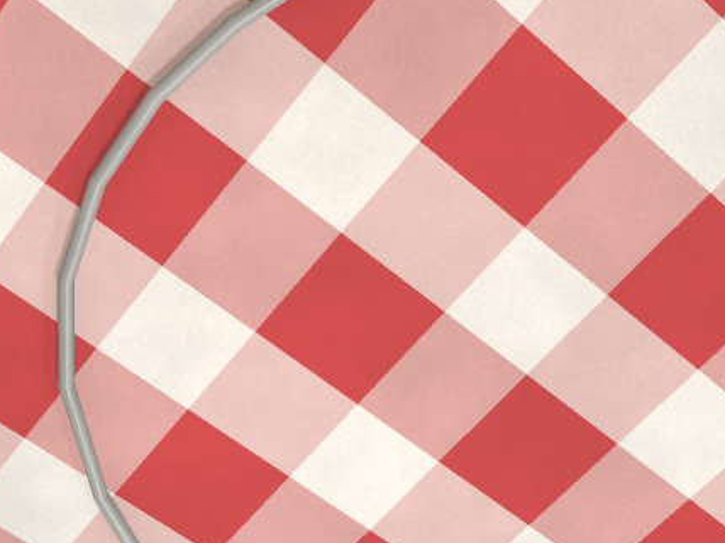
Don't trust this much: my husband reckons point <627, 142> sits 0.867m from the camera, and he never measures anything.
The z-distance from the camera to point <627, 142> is 0.212m.
